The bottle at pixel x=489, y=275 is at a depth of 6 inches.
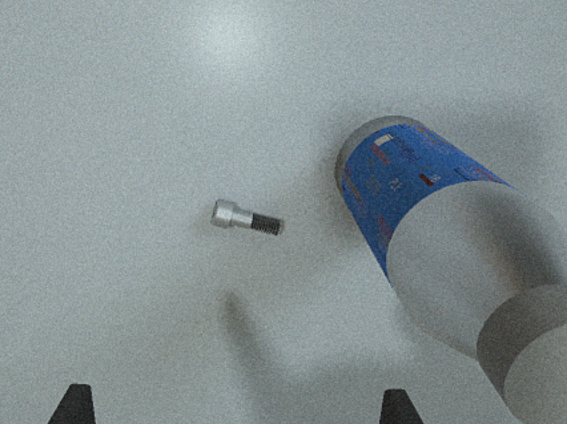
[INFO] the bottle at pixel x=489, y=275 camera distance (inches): 6
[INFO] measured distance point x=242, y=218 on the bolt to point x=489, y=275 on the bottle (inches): 6
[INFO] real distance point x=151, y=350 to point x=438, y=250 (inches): 8
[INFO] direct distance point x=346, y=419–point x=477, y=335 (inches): 9
